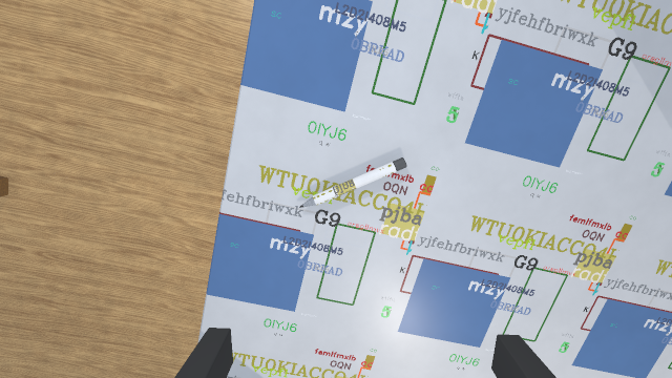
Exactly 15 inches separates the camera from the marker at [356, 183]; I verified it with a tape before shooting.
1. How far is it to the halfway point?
7.5 inches
